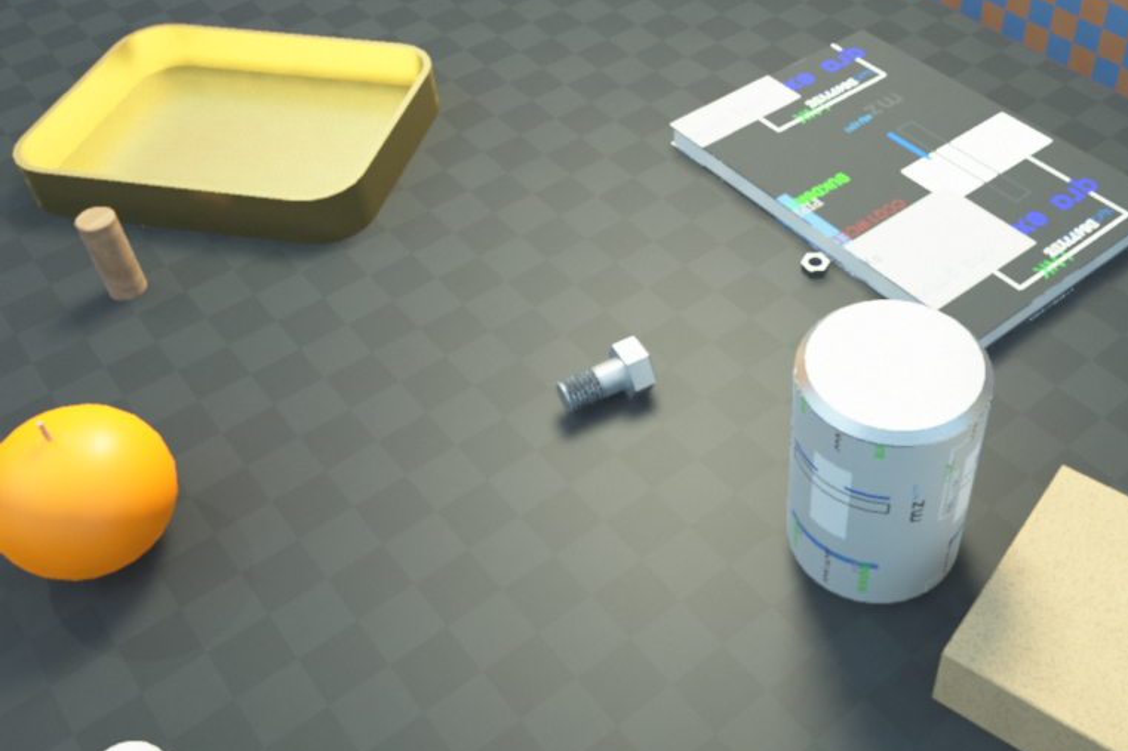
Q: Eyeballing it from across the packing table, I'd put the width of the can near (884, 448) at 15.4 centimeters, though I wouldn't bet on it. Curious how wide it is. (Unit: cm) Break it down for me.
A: Depth ≈ 45.1 cm
Edges: (790, 448), (977, 456)
Size in the image = sqrt((977 - 790)^2 + (456 - 448)^2) = 187 px
Focal length ≈ 1190 px
Actual size = depth * size in the image / focal length = 45.1 * 187 / 1190 = 7.1 cm
